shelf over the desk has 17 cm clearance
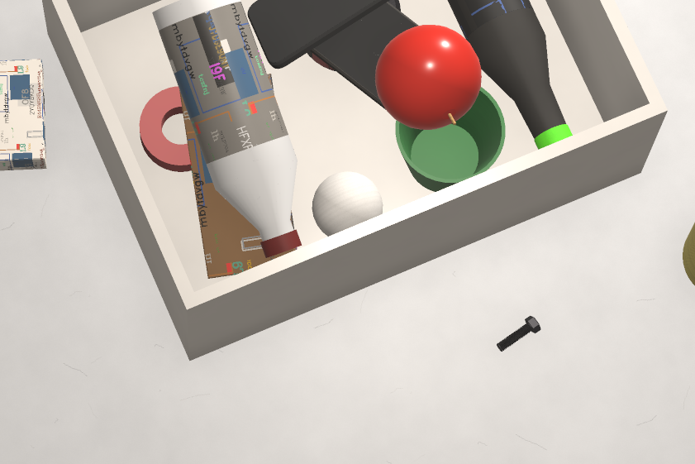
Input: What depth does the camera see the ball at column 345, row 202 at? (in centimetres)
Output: 257 cm
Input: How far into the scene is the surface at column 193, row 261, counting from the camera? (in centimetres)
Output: 261 cm
